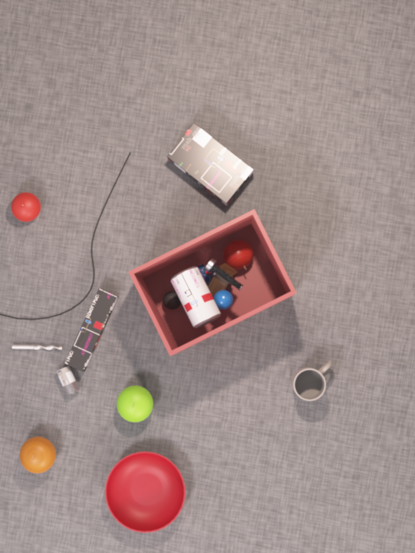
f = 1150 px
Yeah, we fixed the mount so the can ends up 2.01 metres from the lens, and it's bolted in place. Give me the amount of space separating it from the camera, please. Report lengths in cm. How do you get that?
Depth ≈ 201.0 cm (given)
So the depth is 201.0 cm.
